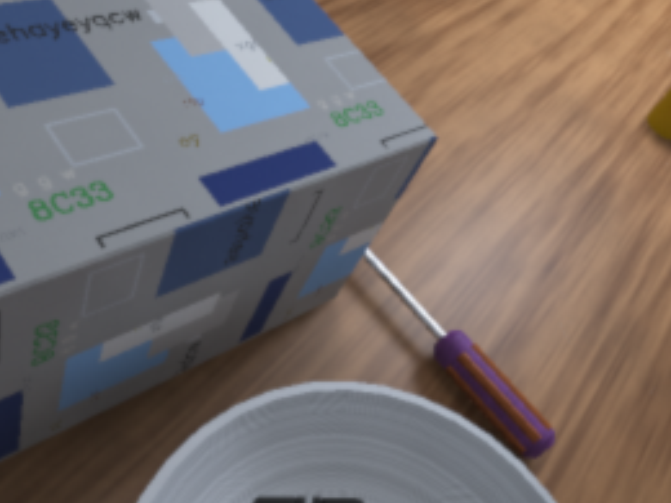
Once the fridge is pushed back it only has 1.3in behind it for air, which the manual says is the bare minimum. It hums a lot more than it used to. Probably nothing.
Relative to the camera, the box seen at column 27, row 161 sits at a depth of 7in.
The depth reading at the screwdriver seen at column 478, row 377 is 11in.
